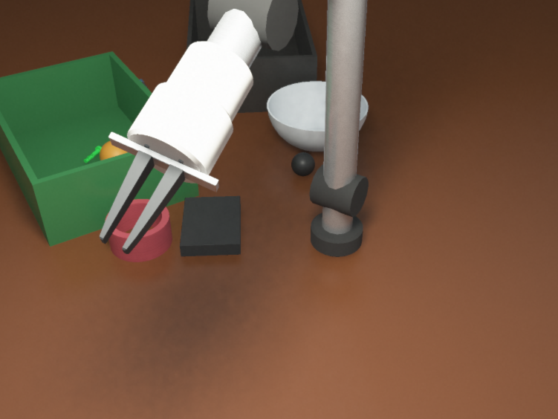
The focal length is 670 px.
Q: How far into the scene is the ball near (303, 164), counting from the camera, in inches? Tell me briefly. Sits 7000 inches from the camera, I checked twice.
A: About 46.6 inches, going by the photo. Is 7000 inches a typo?
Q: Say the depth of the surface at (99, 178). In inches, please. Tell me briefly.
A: Depth: 41.1 inches.
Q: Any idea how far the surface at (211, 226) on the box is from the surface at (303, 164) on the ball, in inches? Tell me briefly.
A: Roughly 8.7 inches.
